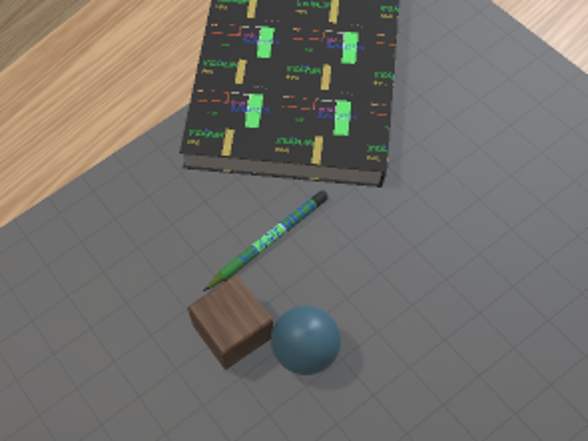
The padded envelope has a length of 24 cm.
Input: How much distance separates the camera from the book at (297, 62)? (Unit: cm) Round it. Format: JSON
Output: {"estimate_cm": 47}
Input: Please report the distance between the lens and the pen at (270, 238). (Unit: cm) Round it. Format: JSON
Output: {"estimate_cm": 42}
